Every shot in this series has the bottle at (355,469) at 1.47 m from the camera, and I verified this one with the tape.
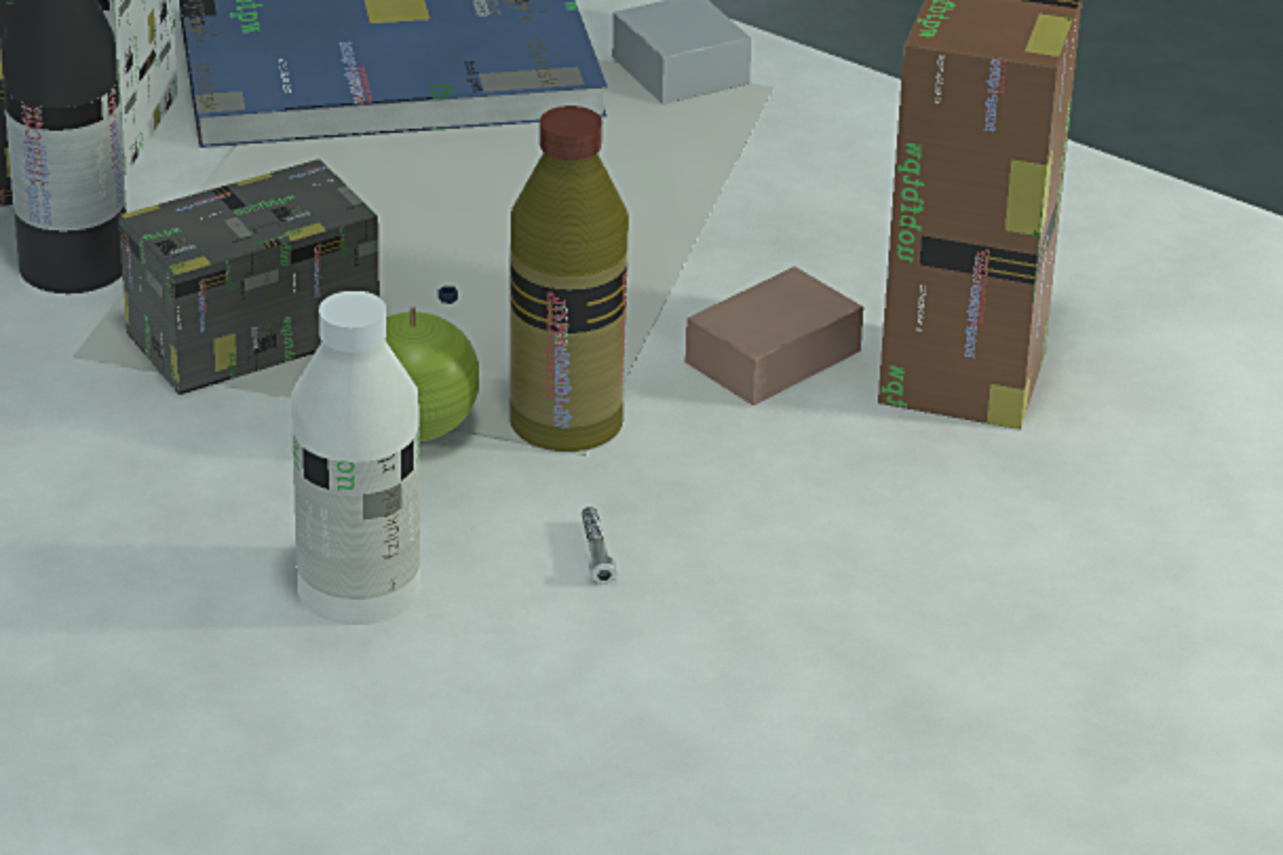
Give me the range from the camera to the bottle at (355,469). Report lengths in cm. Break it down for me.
Depth ~ 147.0 cm (your figure)
No estimate is needed, so the answer is 147.0 cm.
